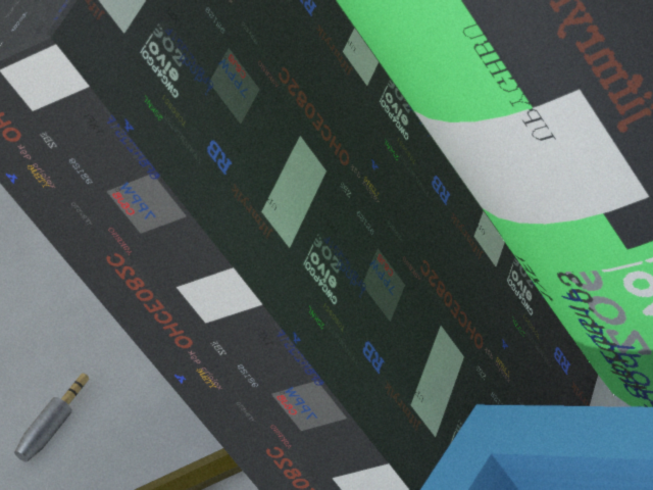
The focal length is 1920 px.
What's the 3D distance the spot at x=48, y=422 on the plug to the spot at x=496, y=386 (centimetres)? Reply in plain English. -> ~24 centimeters
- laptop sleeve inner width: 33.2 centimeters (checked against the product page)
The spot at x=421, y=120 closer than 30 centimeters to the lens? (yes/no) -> no
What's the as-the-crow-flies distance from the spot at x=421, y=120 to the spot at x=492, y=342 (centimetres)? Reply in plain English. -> Close to 9.2 centimeters.
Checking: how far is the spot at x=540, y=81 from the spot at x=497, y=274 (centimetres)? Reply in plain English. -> It comes to 12.6 centimeters.
